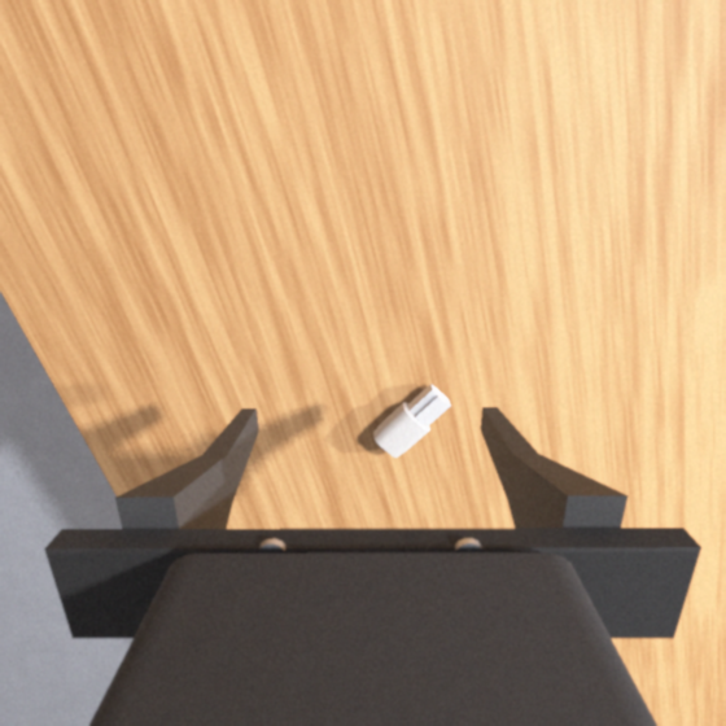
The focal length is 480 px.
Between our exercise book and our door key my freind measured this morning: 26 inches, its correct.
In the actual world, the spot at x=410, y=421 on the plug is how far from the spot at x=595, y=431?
4 inches

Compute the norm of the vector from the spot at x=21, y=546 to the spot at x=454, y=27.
56 inches

